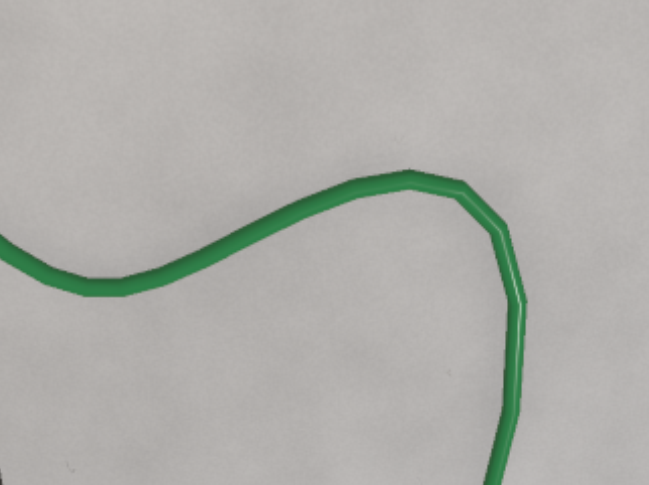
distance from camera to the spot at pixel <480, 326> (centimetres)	19.3
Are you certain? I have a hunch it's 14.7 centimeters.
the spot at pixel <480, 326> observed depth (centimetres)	19.3
